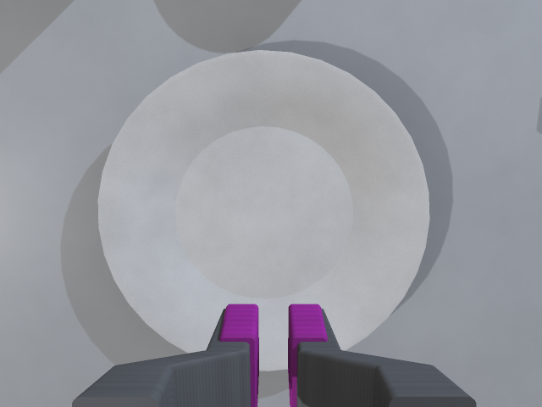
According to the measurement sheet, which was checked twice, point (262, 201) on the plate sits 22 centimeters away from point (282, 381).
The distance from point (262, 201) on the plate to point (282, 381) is 22 centimeters.
